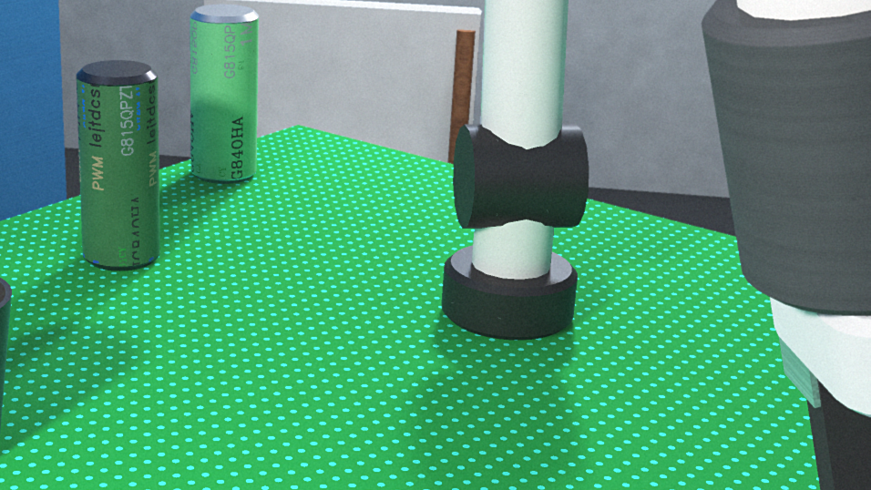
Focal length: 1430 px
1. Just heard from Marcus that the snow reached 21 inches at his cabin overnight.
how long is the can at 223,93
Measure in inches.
5.5 inches
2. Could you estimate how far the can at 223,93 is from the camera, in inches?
43.6 inches
